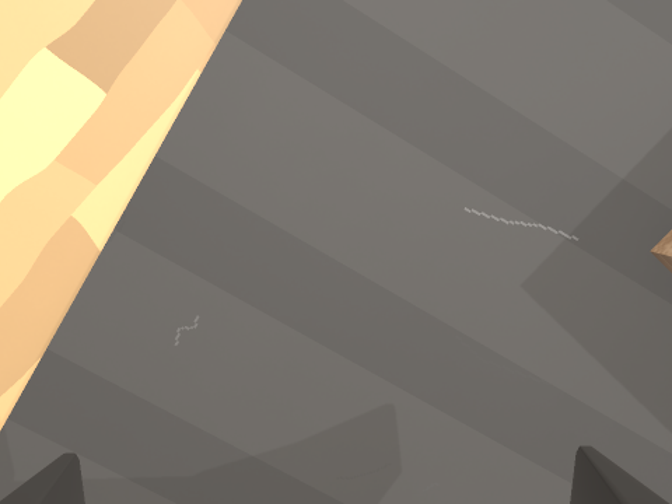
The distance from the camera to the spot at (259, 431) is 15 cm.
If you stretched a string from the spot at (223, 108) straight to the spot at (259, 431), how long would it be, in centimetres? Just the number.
7.1
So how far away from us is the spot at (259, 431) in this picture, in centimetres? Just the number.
15
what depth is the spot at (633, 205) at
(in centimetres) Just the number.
14.7
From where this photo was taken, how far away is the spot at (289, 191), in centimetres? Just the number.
14.3
